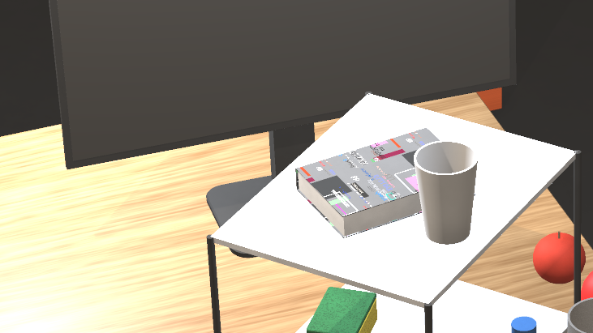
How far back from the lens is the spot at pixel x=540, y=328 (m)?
~4.04 meters
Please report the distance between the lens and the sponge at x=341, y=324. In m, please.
~4 meters
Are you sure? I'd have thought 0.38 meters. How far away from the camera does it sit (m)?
~4 meters
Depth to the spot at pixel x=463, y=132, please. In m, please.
~3.98 meters
